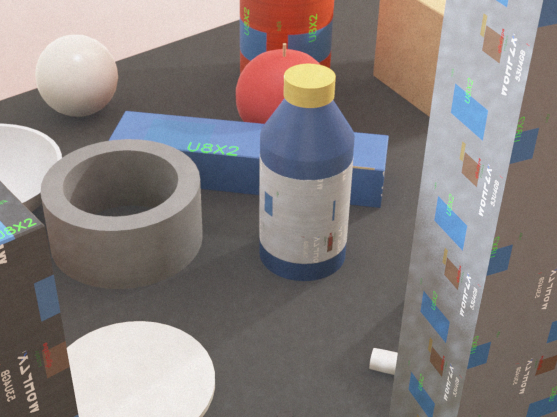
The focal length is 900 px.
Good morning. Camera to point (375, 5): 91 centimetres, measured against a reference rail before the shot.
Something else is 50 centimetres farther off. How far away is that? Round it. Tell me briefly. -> That comes to 141 centimetres.
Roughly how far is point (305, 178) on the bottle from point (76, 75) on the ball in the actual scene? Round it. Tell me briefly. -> It comes to 25 centimetres.
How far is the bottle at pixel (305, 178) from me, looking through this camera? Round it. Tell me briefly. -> The depth is 52 centimetres.
